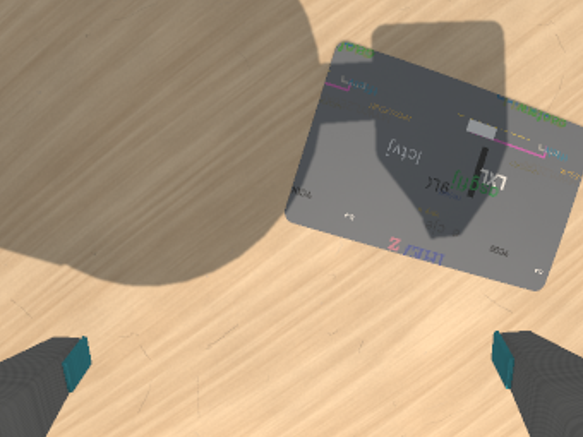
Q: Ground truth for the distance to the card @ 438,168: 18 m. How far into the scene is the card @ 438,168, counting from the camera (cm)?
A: About 18 centimeters, going by the photo. Is 18 m a typo?
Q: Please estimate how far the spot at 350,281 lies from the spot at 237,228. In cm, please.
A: Around 4 centimeters.
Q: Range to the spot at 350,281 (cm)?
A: It's roughly 18 centimeters from the lens.
